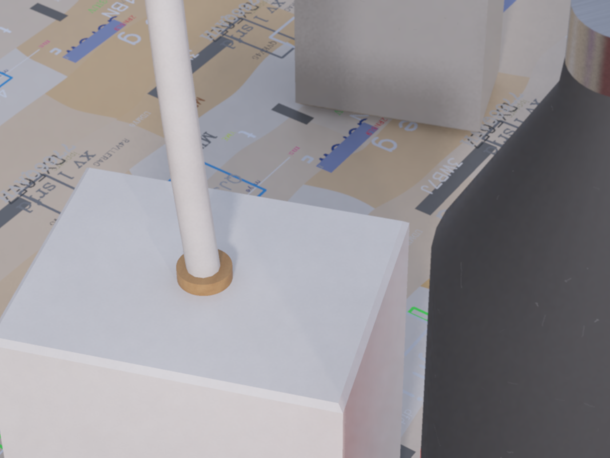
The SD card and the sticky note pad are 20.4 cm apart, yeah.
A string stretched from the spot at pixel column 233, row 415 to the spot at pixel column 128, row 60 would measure 39.8 cm.
